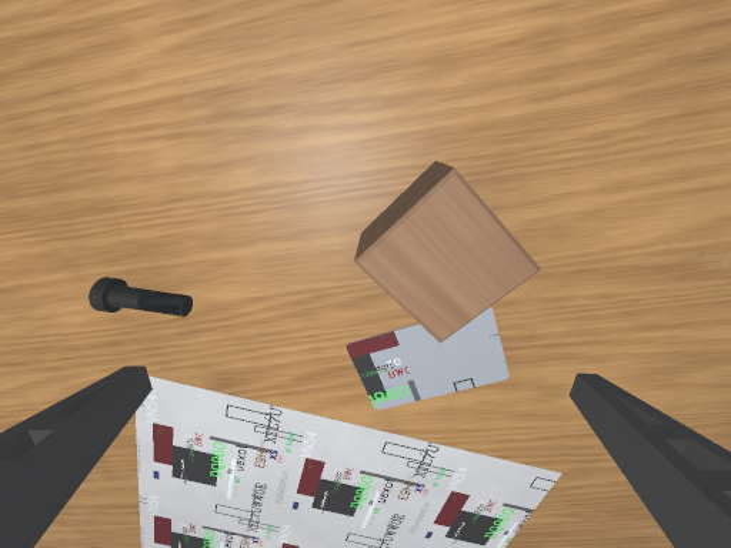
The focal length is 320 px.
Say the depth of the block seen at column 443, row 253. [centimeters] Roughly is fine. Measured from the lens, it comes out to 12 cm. 12
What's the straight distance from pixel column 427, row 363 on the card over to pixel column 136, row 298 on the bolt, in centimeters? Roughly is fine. 17
